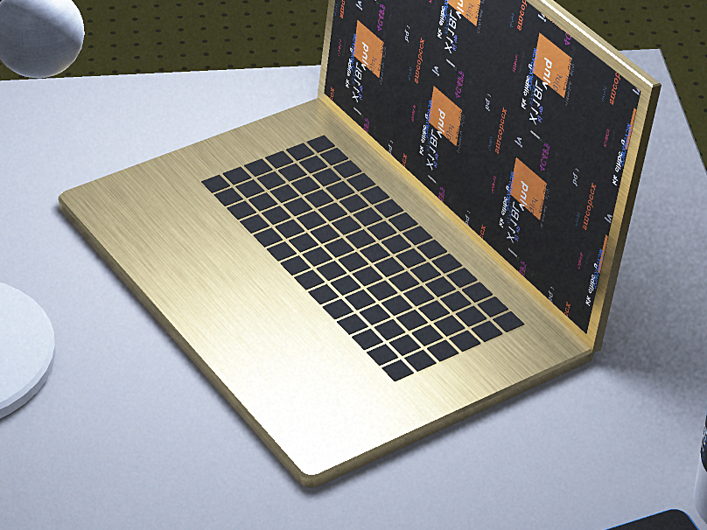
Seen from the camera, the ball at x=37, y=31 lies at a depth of 1.31 meters.
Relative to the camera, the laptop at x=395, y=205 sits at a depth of 1.64 meters.
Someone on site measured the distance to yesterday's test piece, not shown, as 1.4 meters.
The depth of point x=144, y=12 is 3.55 meters.
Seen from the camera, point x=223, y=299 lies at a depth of 1.56 meters.
